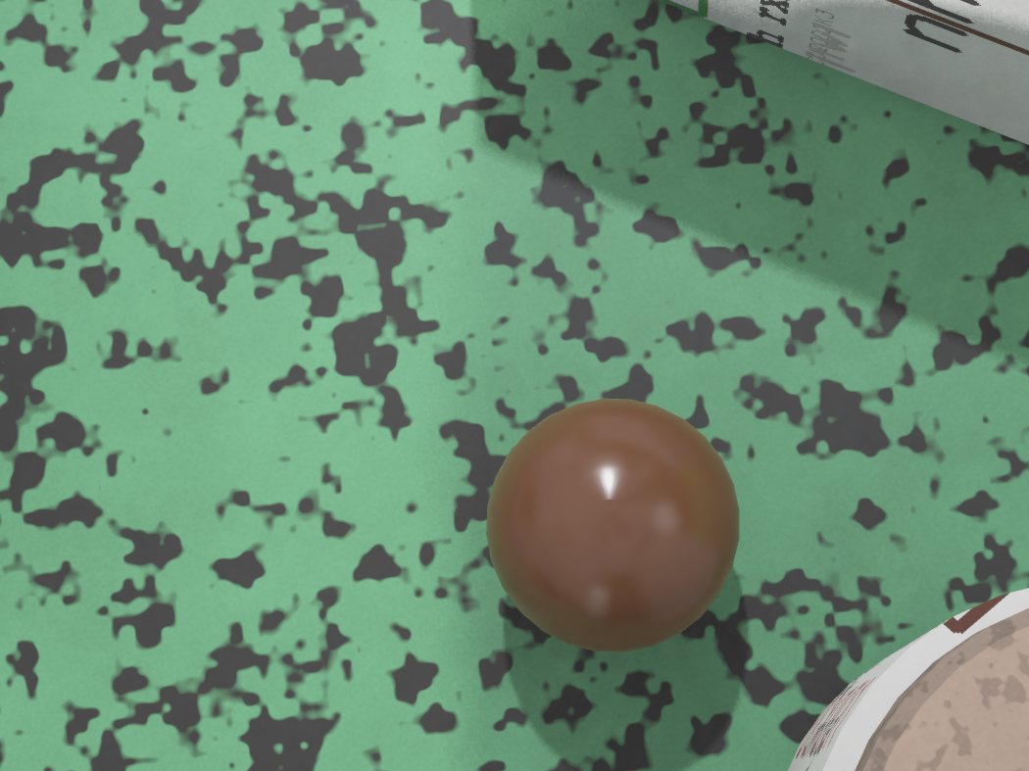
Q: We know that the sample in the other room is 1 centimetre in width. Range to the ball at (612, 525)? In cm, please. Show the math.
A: Real span ≈ 4.1 cm
Edges: (491, 494), (734, 555)
Span in pixels = √((734 - 491)² + (555 - 494)²) = 251 px
Focal length ≈ 1880 px
Depth = focal length × real span / span in pixels = 1880 × 4.1 / 251 = 30.7 cm
